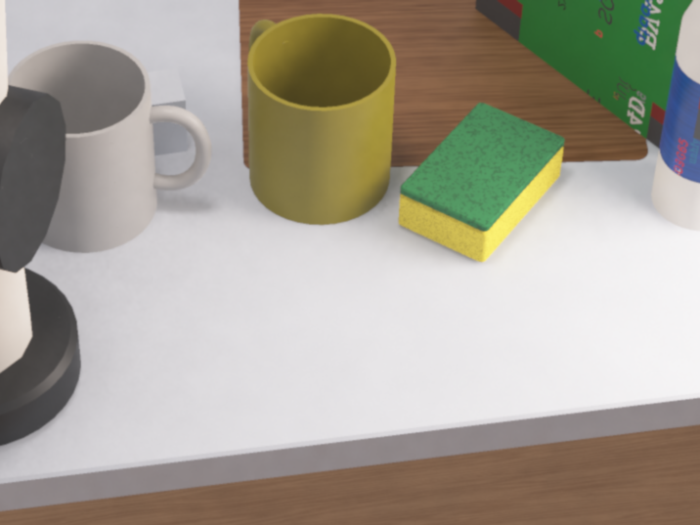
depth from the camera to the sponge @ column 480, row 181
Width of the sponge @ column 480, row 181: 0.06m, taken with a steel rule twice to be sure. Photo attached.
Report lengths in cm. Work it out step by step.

Actual size: about 6.0 cm (from the question)
Edges: (440, 145), (523, 217)
Size in pixels = sqrt((523 - 440)^2 + (217 - 145)^2) = 110 px
Focal length: about 2170 px
Distance = focal length * actual size / size in pixels = 2170 * 6.0 / 110 = 118.4 cm
